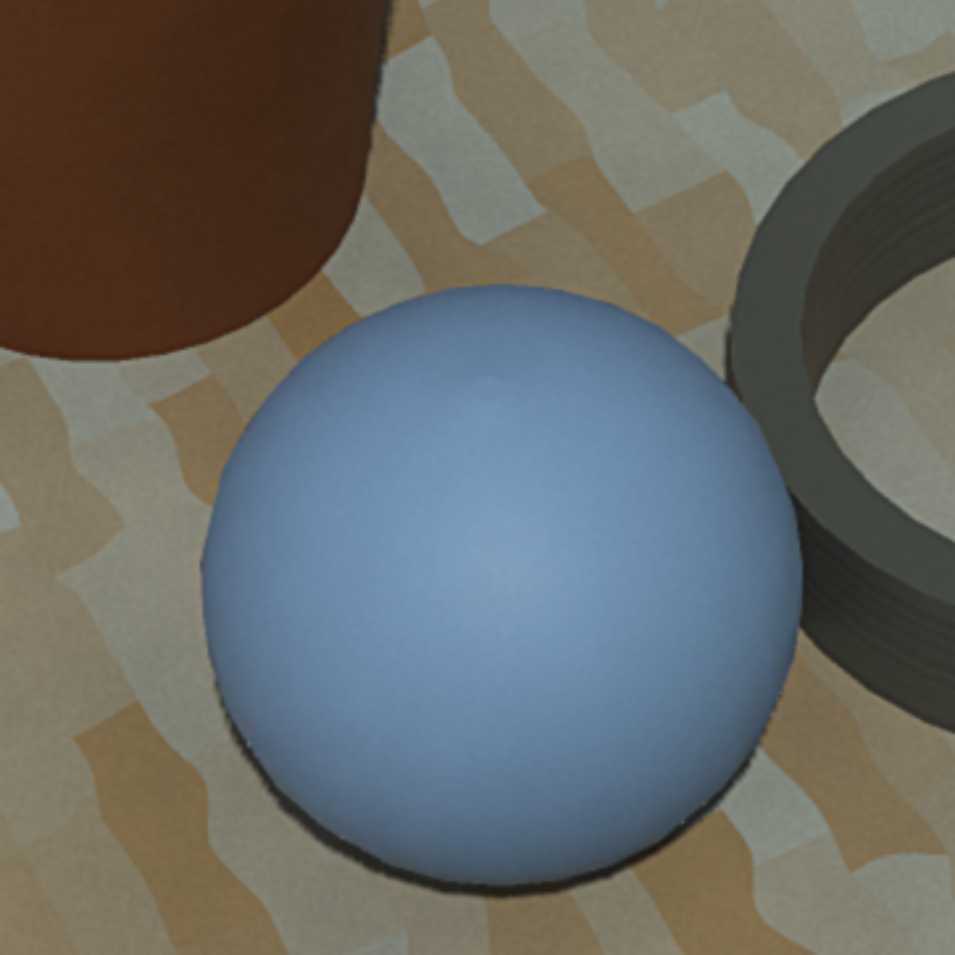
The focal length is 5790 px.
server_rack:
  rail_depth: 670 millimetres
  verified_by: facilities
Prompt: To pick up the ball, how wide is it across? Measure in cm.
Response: ~6.5 centimetres

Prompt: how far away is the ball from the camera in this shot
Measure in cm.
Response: ~61.1 centimetres

